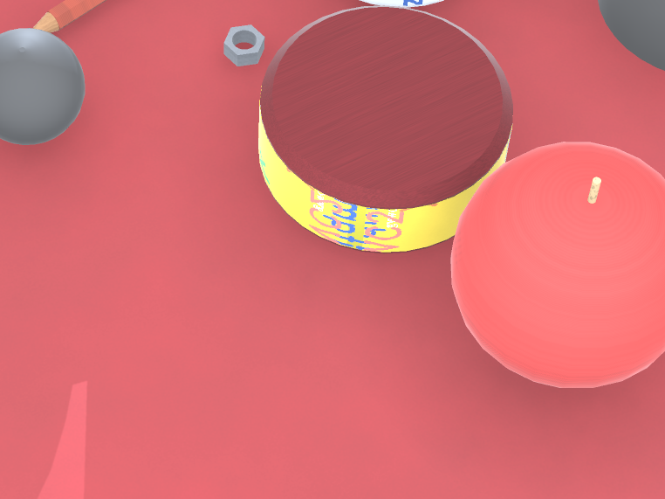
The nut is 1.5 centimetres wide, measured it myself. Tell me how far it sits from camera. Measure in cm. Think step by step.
True size: about 1.5 cm (given)
Opposite edges: (224, 45), (263, 45)
Apparent size = 263 - 224 = 39 px
Focal length: about 2100 px
Depth = focal length * true size / apparent size = 2100 * 1.5 / 39 = 80.8 cm
